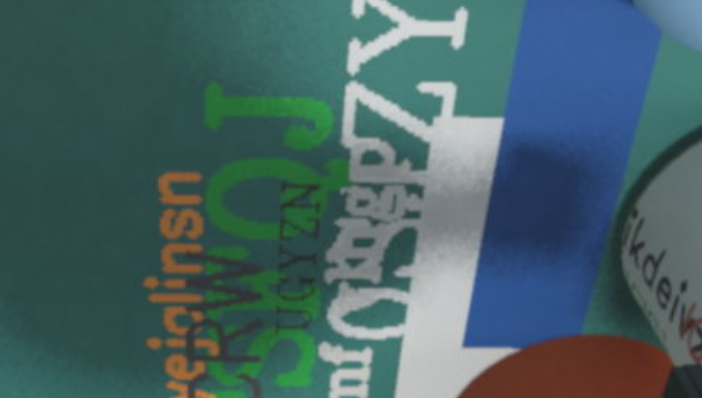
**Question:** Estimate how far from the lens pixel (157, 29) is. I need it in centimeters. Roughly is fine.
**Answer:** Roughly 17 cm.

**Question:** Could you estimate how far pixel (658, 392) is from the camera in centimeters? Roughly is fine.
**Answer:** It's about 21 cm away.

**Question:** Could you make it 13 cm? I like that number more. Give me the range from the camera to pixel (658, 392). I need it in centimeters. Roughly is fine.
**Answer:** It's about 21 cm away.

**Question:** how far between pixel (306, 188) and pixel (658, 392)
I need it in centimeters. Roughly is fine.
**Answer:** That's roughly 9 cm.

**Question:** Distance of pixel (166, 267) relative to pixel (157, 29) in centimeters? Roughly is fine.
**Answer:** Just about 5 cm.

